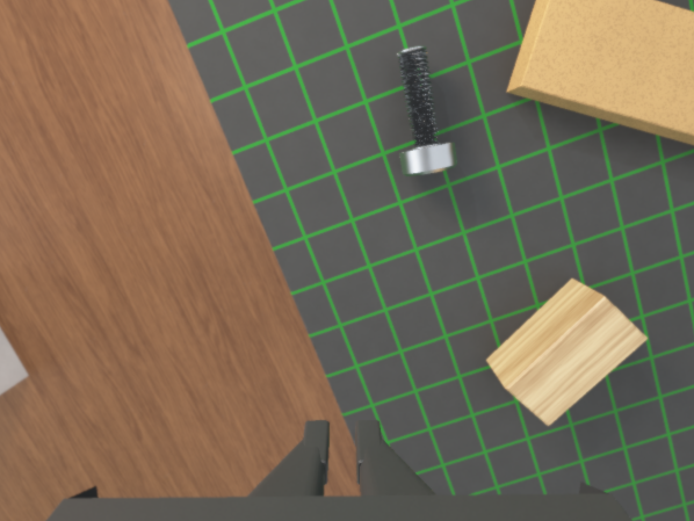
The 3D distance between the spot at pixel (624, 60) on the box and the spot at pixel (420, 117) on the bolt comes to 13.5 cm.
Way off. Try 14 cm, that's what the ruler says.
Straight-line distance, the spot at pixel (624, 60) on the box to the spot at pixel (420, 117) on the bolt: 14 cm.
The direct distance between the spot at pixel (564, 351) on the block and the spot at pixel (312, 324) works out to 19.4 cm.
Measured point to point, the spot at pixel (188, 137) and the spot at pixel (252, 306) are 51.3 cm apart.
